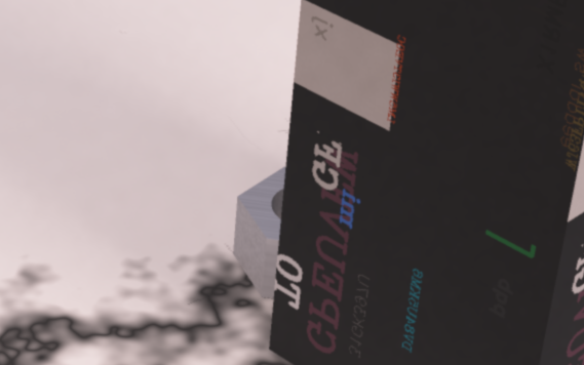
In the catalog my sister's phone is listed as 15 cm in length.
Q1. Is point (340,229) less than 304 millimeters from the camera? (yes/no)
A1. No

